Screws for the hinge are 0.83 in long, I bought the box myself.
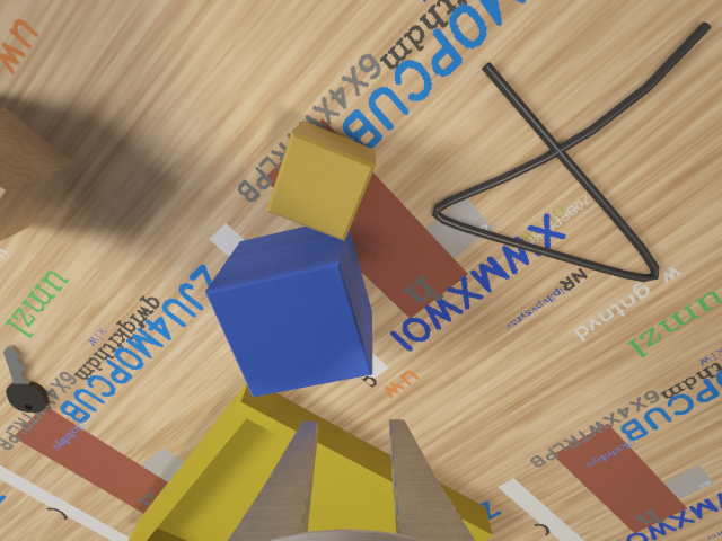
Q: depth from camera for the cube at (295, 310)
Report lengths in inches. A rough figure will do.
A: 6 in
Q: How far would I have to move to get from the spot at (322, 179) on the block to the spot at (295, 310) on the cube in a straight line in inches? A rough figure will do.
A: 2 in
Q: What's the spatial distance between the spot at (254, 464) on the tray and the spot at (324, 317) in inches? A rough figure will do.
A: 5 in
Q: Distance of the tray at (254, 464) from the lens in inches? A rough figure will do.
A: 10 in
